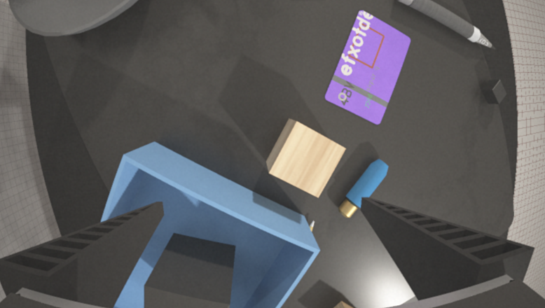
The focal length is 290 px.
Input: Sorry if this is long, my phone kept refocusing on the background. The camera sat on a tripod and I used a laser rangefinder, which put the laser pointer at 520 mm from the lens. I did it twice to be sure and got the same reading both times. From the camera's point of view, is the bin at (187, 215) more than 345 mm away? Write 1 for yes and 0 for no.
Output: 0
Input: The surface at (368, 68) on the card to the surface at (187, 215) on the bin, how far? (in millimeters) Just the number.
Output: 197
